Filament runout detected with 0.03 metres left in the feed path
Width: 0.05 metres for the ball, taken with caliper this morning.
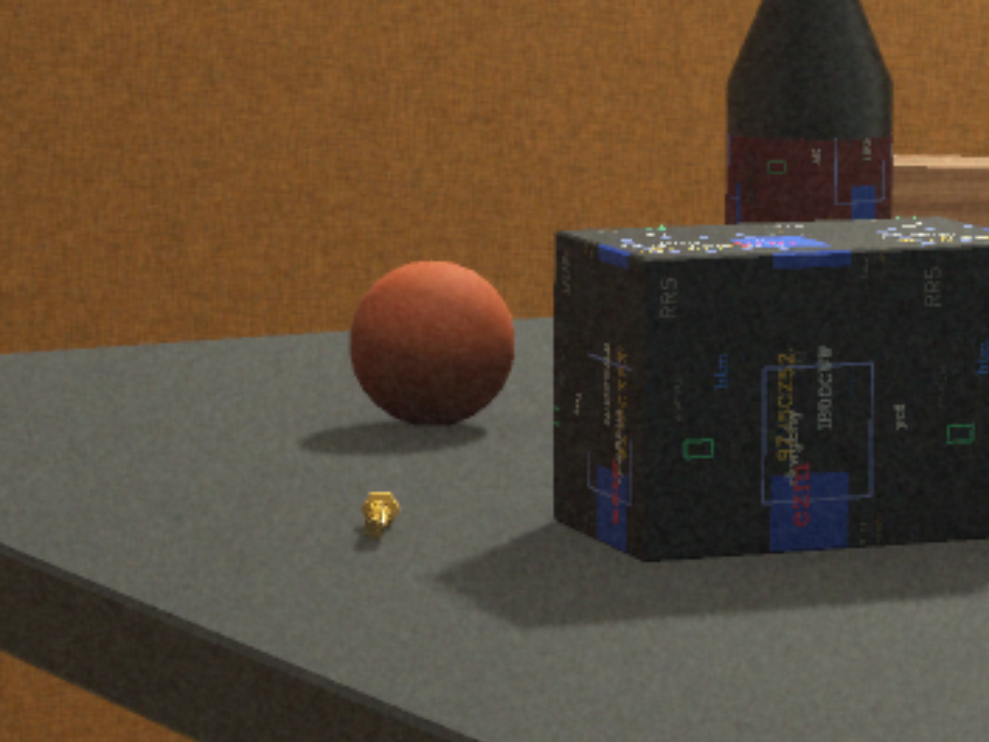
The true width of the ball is 0.05 metres.
